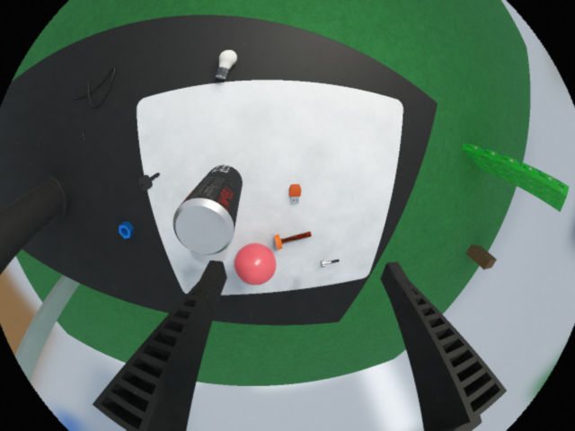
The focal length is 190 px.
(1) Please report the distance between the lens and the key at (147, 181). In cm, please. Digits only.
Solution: 23.1
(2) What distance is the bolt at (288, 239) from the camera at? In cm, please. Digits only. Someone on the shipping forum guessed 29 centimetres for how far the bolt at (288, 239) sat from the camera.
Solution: 30
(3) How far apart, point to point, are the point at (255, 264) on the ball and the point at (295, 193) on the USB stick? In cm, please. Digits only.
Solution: 11.6
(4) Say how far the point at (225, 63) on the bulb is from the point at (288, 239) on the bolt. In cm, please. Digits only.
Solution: 26.8
